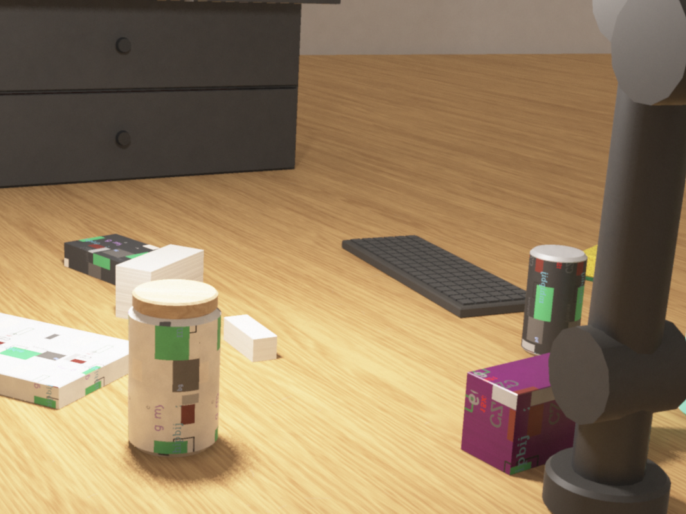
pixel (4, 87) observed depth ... 2.024 metres
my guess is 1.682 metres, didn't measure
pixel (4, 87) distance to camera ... 2.024 metres
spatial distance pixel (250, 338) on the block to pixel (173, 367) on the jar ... 0.276 metres
